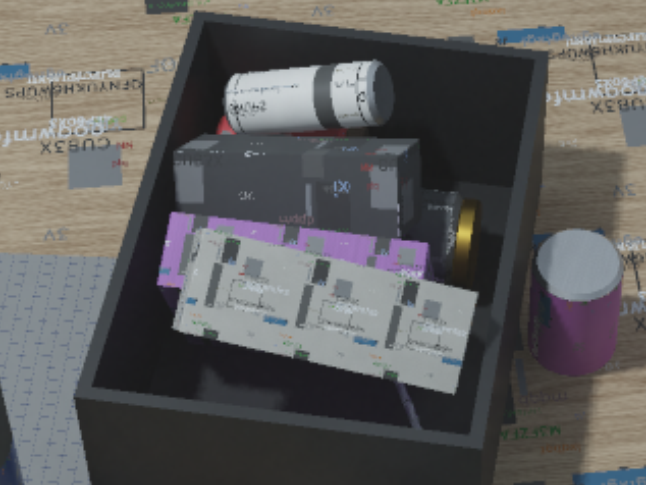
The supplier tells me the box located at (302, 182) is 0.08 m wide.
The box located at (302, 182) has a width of 0.08 m.
